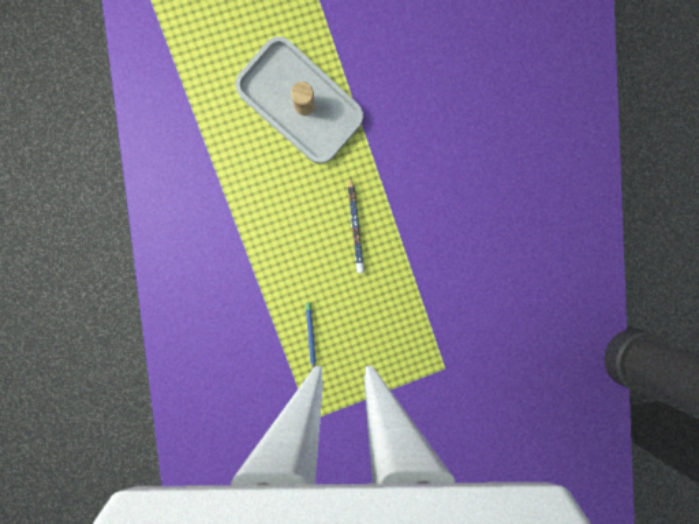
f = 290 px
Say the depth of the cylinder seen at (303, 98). Somewhere near 358 millimeters.
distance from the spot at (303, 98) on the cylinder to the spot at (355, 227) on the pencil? About 171 millimeters apart.
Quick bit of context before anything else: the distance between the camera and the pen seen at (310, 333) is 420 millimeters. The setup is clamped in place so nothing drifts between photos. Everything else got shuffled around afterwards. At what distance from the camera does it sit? You said it's 420 millimeters.
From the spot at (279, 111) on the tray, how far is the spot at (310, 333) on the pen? Straight line: 318 millimeters.
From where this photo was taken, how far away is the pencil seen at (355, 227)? The depth is 416 millimeters.
